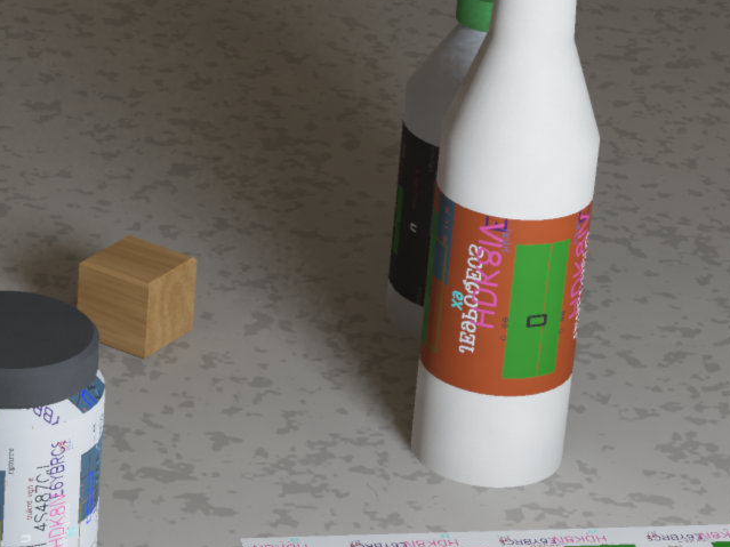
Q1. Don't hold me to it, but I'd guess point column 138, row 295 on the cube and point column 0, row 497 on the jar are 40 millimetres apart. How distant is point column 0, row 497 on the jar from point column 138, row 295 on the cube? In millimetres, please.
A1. 278 millimetres

